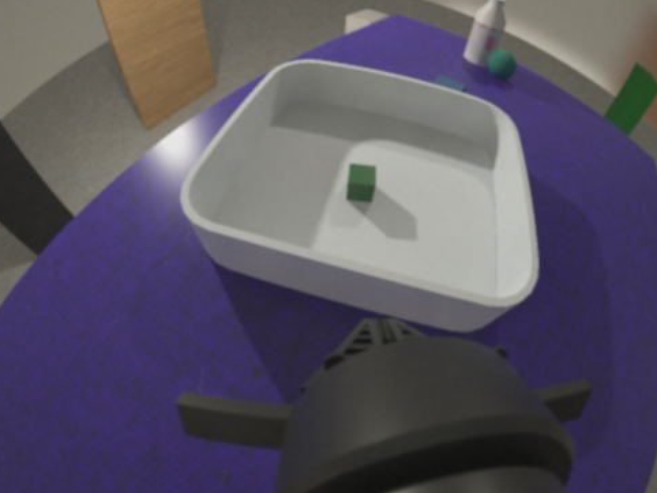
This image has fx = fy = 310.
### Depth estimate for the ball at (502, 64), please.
17 inches

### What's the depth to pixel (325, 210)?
12 inches

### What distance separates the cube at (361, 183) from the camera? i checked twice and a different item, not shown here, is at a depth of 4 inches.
11 inches

